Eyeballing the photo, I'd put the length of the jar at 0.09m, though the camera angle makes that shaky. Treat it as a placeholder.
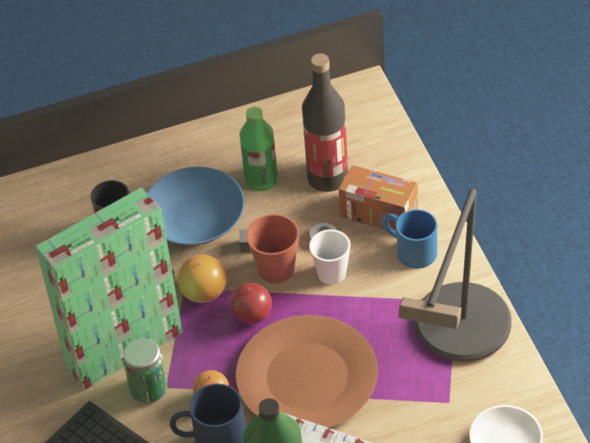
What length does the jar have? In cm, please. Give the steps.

Depth ≈ 315.3 cm
Opposite edges: (138, 338), (151, 402)
Size in pixels = sqrt((151 - 138)^2 + (402 - 338)^2) = 65 px
Focal length ≈ 1900 px
True size = depth * size in pixels / focal length = 315.3 * 65 / 1900 = 10.8 cm
